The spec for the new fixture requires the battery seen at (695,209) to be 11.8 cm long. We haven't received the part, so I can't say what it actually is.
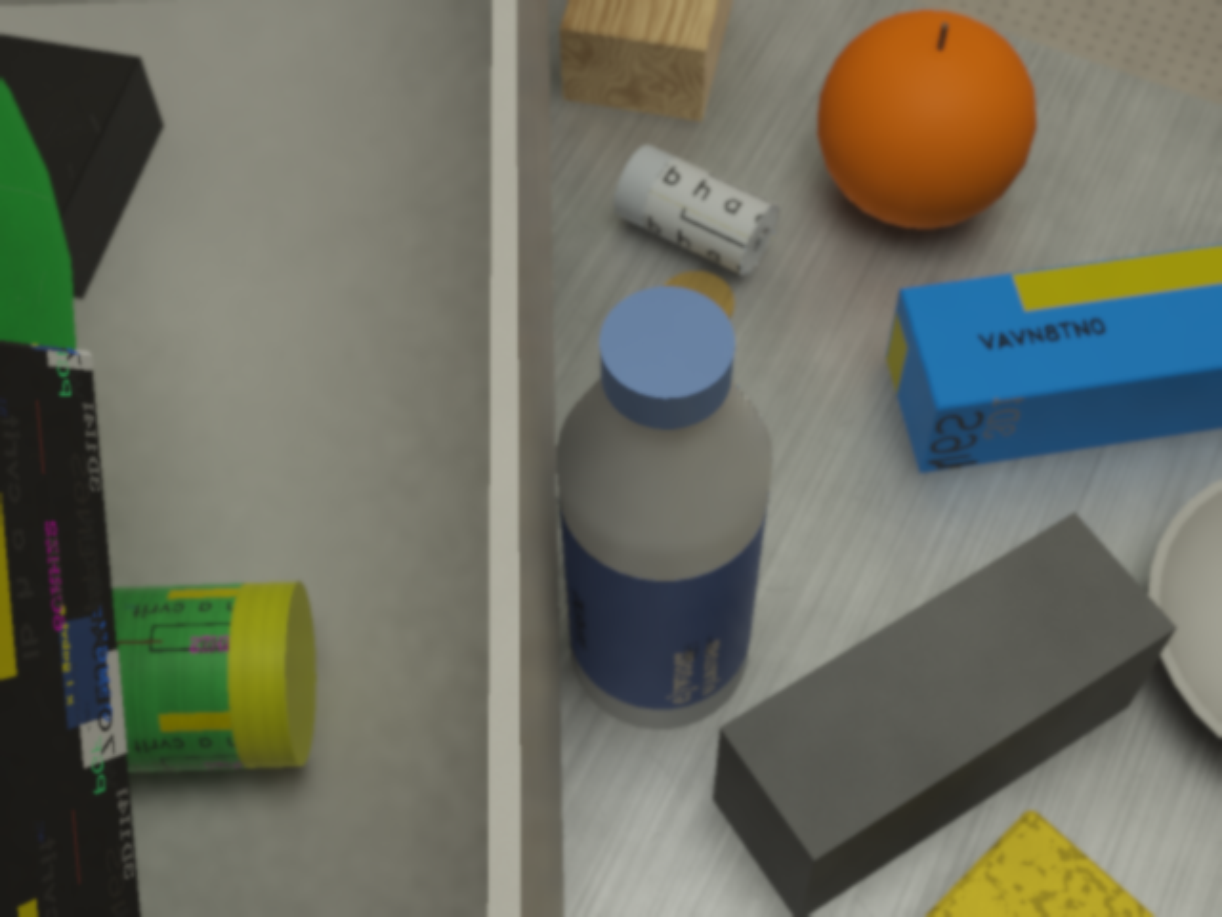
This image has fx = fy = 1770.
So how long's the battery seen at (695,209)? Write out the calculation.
Depth ~ 58.9 cm
Endpoints: (621, 173), (768, 243)
Span in the image = sqrt((768 - 621)**2 + (243 - 173)**2) = 163 px
Actual span = depth * span in the image / focal length = 58.9 * 163 / 1770 = 5.4 cm
